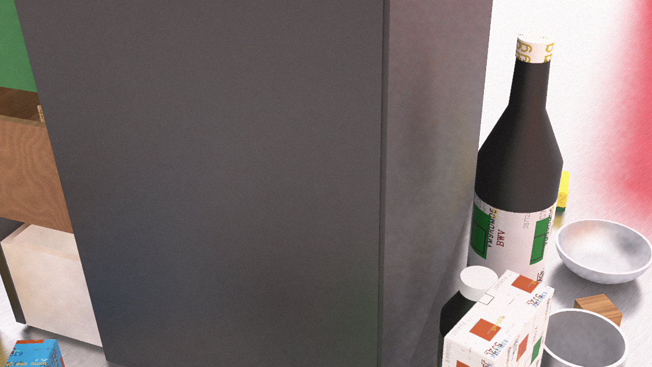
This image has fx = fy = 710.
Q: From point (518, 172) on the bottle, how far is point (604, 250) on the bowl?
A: ~27 cm
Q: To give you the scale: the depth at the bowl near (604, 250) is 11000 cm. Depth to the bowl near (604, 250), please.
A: It looks closer to 83 cm, so I'd double-check that 11000 cm.
